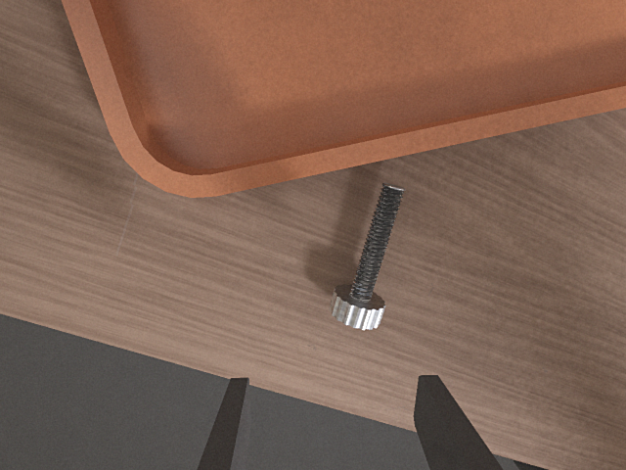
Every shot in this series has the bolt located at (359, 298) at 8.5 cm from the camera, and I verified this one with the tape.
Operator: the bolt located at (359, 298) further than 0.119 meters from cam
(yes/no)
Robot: No.
